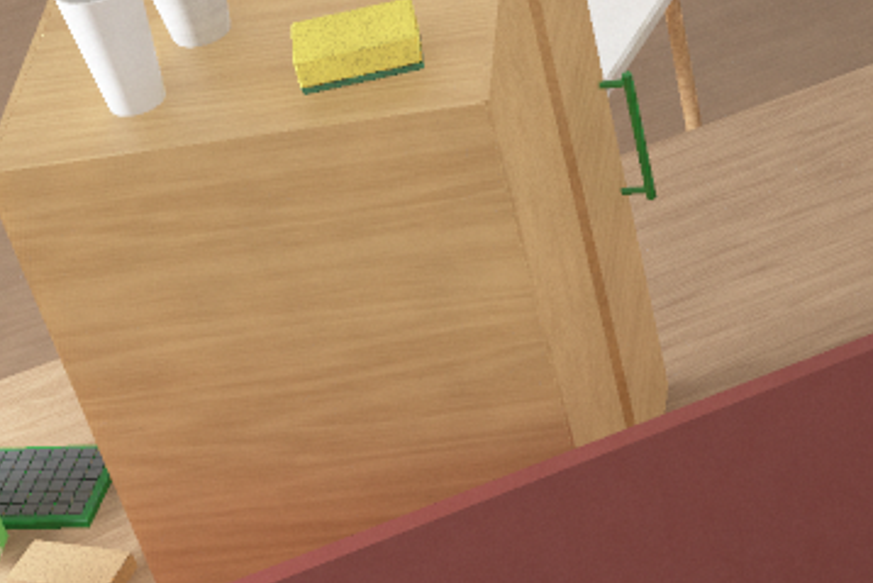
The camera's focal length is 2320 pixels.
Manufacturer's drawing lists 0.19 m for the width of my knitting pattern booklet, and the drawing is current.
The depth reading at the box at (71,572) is 2.5 m.
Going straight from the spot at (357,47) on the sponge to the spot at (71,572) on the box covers 0.91 m.
